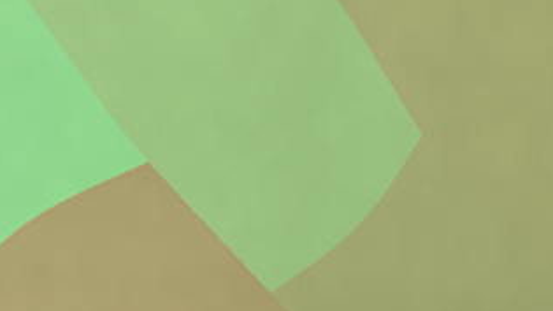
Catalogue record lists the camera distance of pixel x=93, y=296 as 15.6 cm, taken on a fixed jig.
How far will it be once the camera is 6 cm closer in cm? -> 9.6
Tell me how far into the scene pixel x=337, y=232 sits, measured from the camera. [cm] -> 16.7
